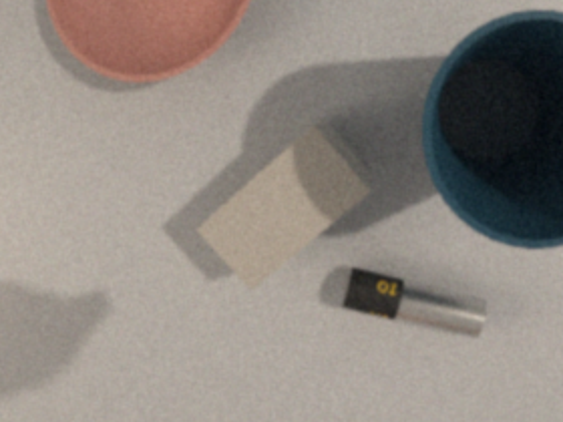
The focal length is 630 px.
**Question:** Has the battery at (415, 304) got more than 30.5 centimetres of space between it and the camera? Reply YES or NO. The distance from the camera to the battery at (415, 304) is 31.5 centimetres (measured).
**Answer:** YES.

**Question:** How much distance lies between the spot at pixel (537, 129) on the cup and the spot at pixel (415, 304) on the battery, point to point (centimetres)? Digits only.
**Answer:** 11.1

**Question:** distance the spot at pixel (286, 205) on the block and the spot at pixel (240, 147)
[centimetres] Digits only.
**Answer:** 5.8

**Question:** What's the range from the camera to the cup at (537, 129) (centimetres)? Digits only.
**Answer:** 29.7

